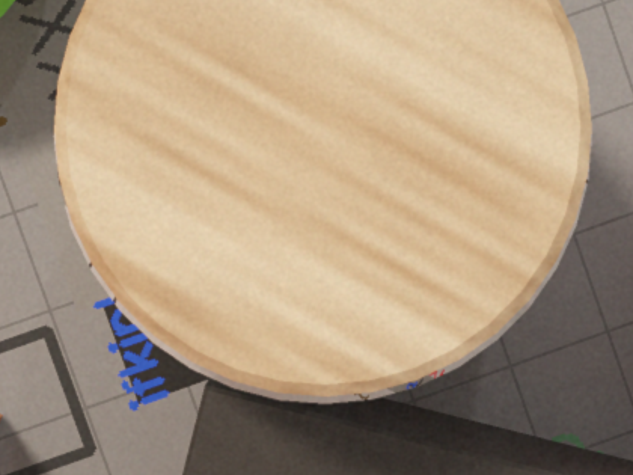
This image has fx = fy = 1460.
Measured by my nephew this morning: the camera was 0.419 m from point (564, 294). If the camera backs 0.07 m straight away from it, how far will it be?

It works out to 0.489 m.

